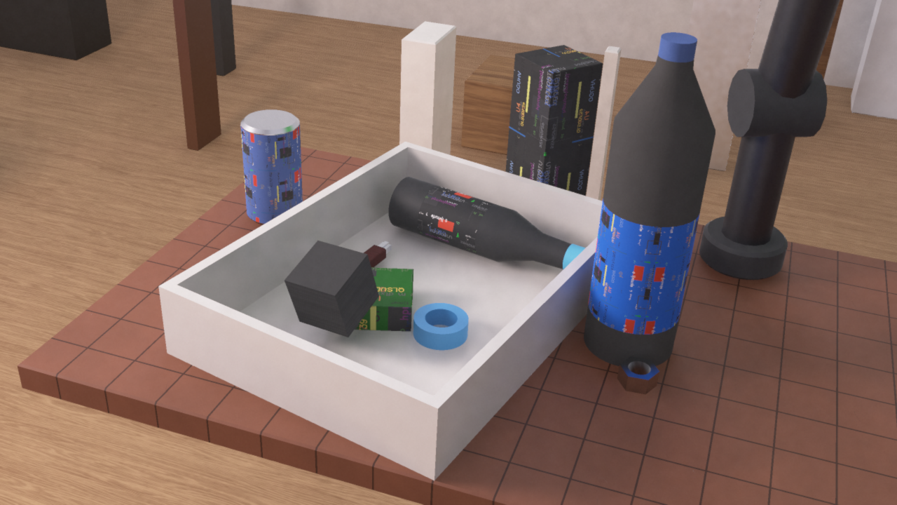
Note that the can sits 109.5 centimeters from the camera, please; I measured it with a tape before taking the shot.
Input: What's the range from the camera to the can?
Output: 109.5 centimeters
